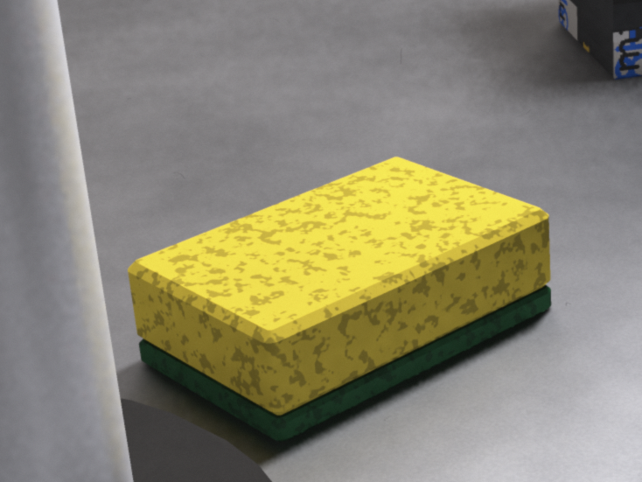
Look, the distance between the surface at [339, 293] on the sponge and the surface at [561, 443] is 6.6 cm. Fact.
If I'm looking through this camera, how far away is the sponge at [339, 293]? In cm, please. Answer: 40.8 cm.
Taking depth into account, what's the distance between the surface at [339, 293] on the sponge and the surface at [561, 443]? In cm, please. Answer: 6.6 cm.
